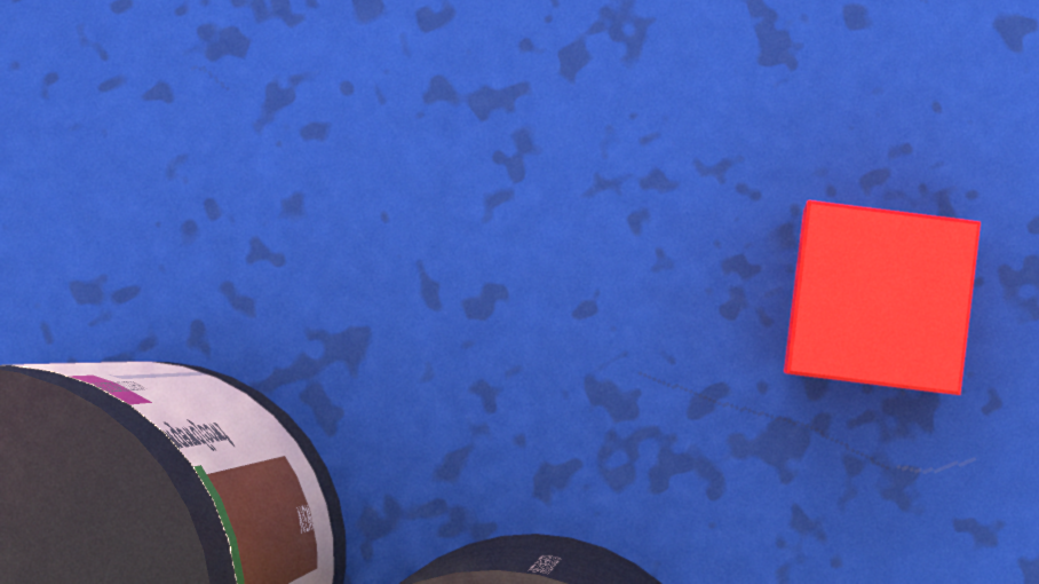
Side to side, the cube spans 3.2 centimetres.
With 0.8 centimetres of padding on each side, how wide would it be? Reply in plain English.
That would be 4.8 centimetres.

